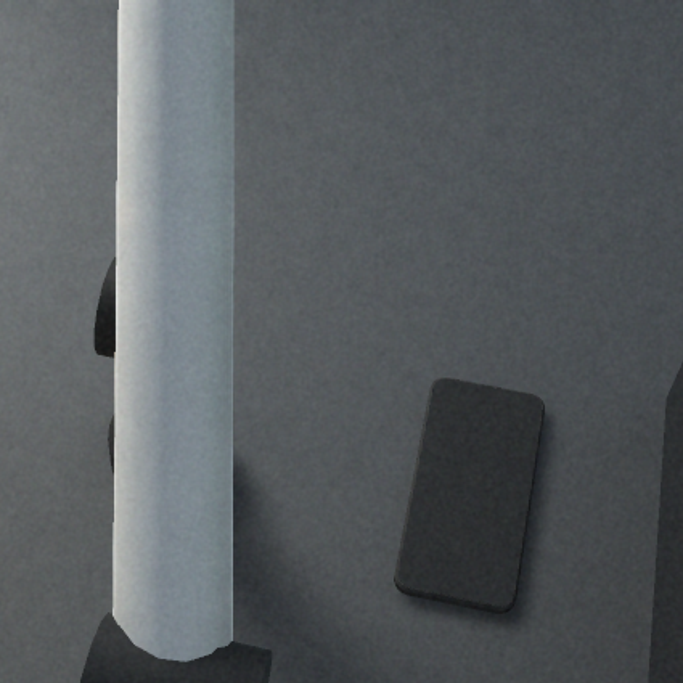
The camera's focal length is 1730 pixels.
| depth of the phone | 1020 millimeters. |
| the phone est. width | 70 millimeters. |
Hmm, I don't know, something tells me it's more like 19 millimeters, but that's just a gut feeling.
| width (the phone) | 70 millimeters. |
